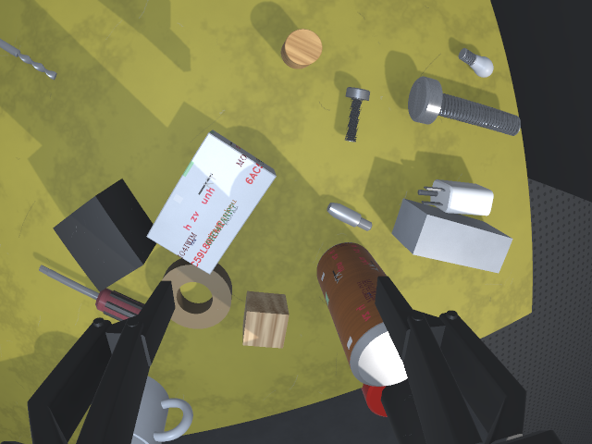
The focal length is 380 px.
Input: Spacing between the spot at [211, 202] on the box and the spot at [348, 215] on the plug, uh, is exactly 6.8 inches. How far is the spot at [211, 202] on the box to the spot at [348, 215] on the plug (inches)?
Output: Straight line: 6.8 inches.
